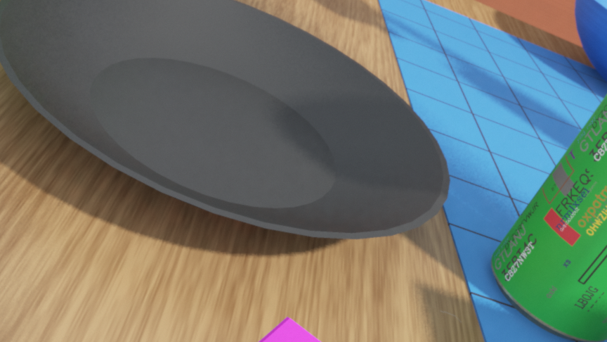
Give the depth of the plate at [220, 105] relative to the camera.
327 millimeters.
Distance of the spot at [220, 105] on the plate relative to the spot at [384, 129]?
75 millimeters.
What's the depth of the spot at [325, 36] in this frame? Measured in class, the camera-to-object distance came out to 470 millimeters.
470 millimeters.
